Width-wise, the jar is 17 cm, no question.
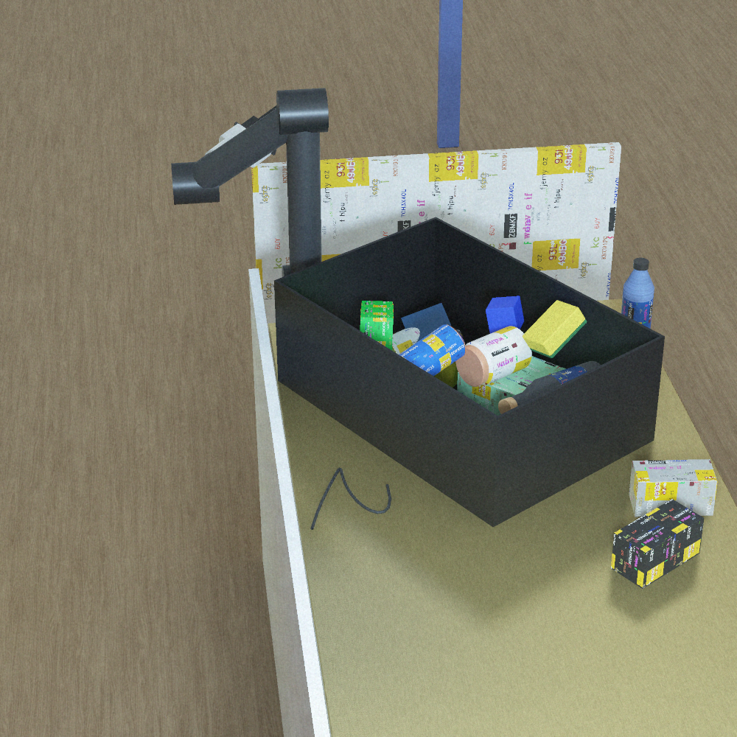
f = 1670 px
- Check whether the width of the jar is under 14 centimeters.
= nope
